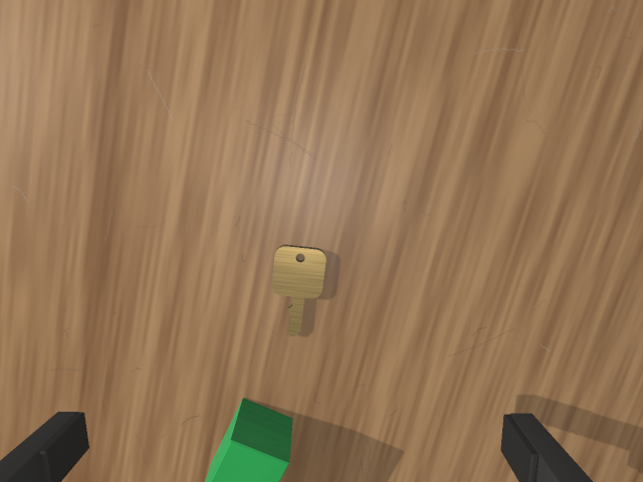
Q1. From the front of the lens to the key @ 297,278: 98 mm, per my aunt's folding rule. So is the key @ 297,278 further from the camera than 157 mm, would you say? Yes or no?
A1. No

